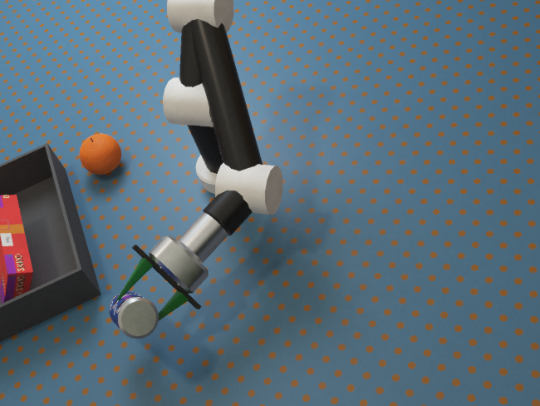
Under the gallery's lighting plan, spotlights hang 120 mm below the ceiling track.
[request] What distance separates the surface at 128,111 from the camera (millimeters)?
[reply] Looks like 1462 mm.
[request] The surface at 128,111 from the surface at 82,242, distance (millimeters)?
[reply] Approximately 317 mm.
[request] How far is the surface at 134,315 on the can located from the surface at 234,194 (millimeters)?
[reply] I'd say 221 mm.
